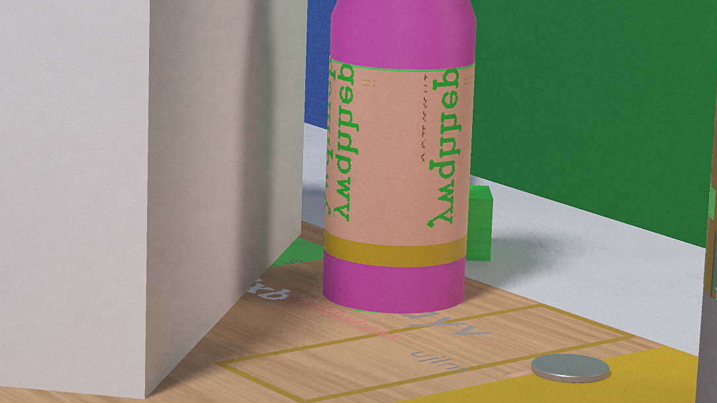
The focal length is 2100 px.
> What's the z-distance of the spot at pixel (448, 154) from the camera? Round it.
Somewhere near 65cm.
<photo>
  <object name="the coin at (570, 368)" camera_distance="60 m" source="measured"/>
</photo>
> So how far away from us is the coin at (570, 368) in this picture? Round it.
That 60 m doesn't fit this picture. I'd estimate 60cm.
